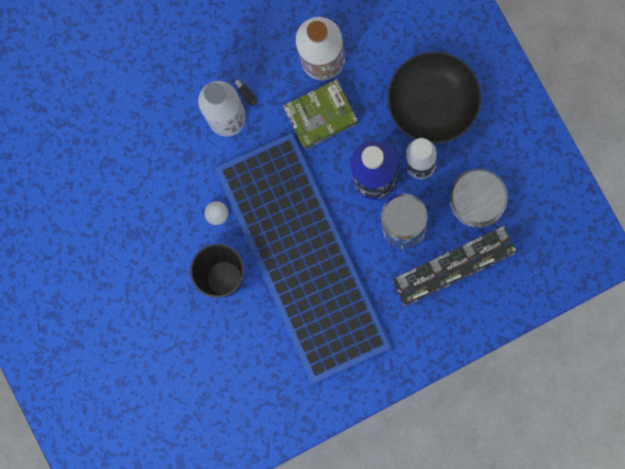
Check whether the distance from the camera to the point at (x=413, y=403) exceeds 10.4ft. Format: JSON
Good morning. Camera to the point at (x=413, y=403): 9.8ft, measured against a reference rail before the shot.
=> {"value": false}
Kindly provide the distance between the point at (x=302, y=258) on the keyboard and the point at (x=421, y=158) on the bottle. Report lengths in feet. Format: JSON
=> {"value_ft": 0.7}
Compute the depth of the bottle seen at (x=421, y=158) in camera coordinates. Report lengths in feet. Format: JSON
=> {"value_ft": 7.5}
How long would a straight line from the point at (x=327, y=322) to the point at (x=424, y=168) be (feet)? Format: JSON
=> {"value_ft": 0.8}
